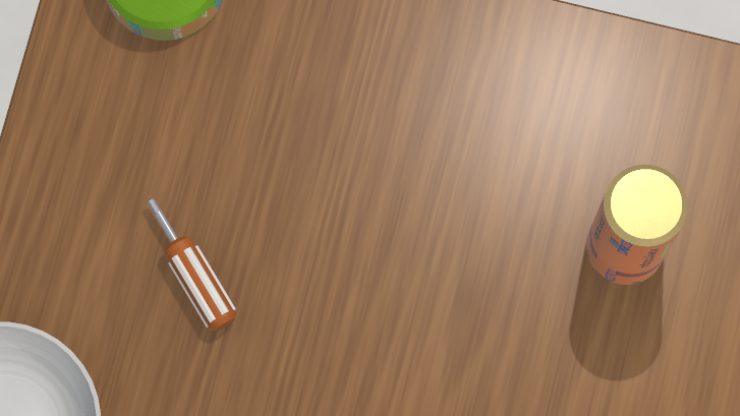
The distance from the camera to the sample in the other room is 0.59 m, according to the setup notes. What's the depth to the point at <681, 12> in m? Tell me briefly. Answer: Approximately 2.47 m.
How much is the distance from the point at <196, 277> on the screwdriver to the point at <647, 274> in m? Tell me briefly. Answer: 0.3 m
